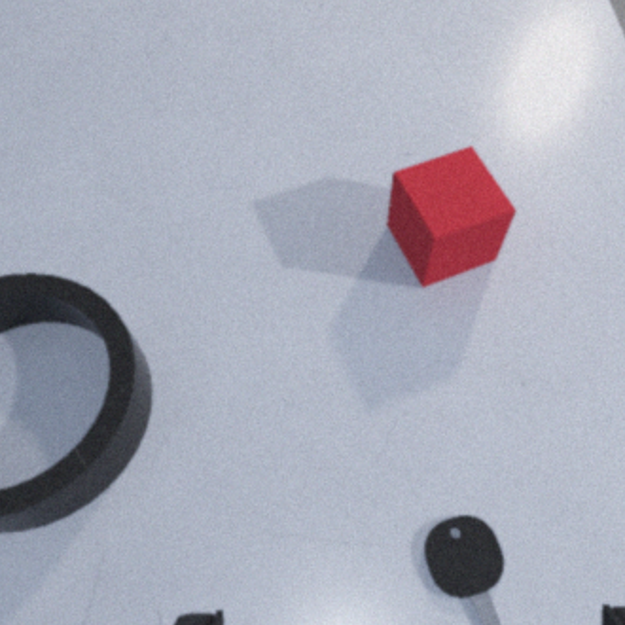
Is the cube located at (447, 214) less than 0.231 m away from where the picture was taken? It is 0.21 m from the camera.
Yes.
